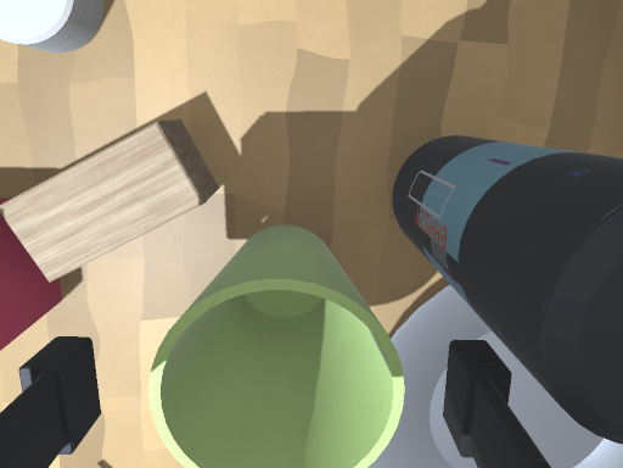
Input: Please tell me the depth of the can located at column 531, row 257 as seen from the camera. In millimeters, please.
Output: 86 mm
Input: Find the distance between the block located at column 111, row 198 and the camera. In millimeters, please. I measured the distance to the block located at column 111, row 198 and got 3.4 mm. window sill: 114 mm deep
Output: I think there's been a mix-up: it looks like 164 mm, not 3.4 mm.
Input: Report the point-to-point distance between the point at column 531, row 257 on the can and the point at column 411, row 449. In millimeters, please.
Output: 179 mm
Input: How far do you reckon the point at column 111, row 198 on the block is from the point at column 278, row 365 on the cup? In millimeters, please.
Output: 91 mm
